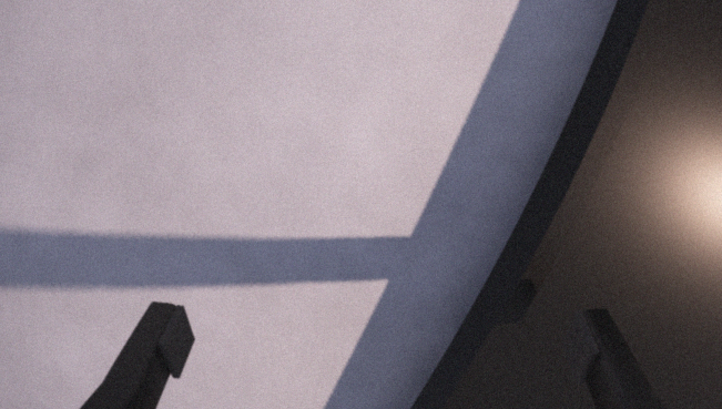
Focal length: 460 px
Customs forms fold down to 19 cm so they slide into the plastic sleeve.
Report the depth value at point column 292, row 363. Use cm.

about 15.2 cm

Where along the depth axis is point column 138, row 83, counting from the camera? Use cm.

about 12.6 cm

